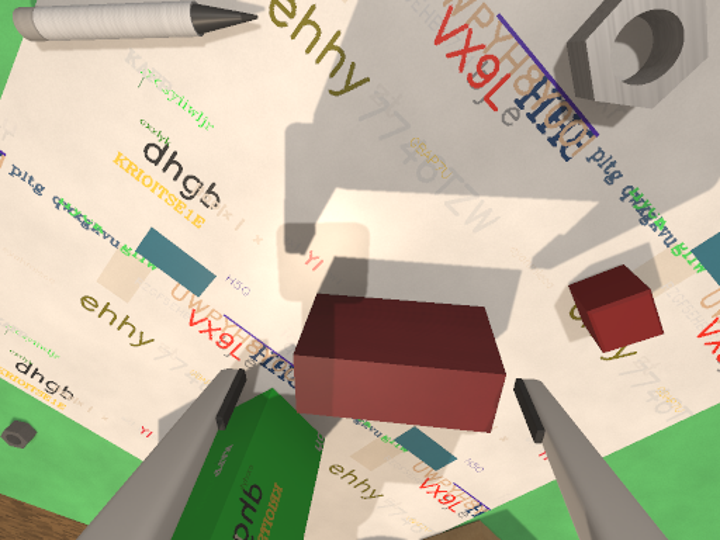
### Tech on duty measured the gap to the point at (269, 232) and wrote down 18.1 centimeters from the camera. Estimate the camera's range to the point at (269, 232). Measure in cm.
18.1

